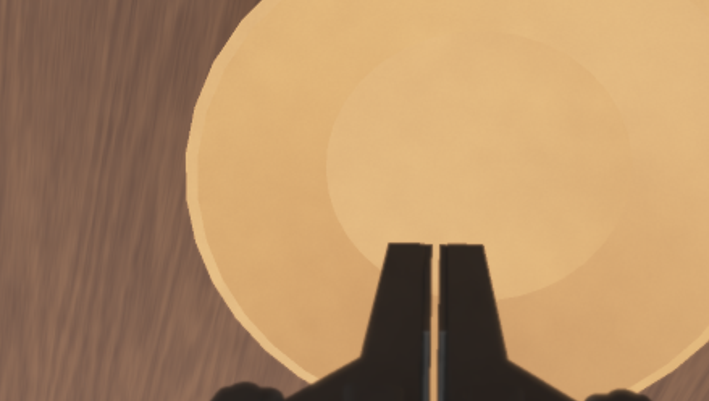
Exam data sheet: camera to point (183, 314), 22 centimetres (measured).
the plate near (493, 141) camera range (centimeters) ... 18.1
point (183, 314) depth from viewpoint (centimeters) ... 22
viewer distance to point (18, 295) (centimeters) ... 22.3
